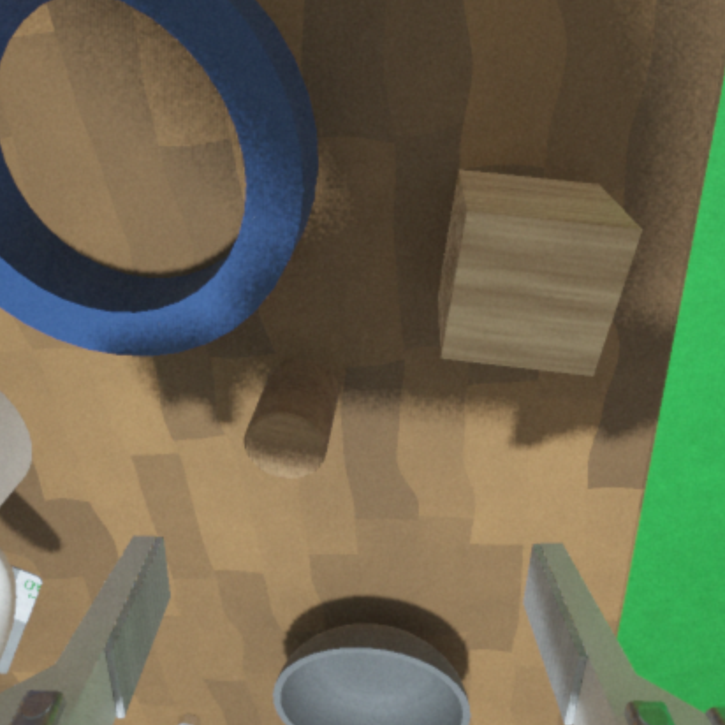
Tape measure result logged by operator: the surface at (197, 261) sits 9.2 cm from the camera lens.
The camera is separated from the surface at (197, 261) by 9.2 cm.
